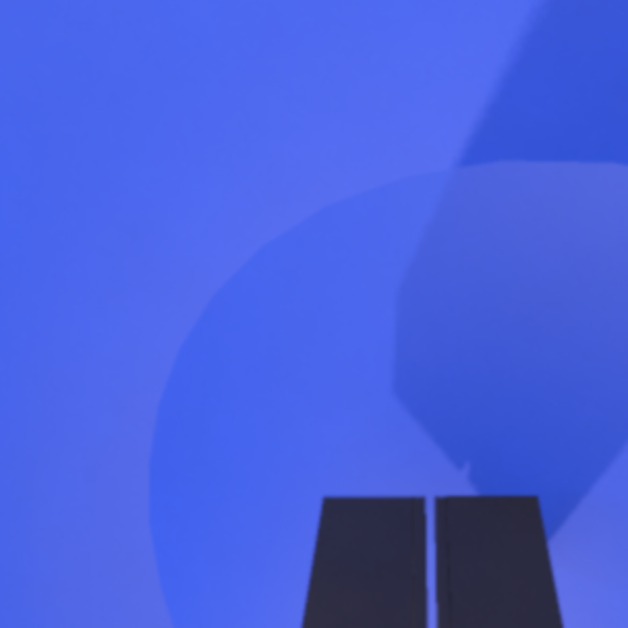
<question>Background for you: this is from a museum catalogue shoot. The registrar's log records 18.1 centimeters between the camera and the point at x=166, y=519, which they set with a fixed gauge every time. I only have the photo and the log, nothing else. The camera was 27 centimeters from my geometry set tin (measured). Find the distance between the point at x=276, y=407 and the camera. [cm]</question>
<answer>~15.2 centimeters.</answer>
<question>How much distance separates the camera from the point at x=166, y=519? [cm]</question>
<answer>18.1 centimeters.</answer>
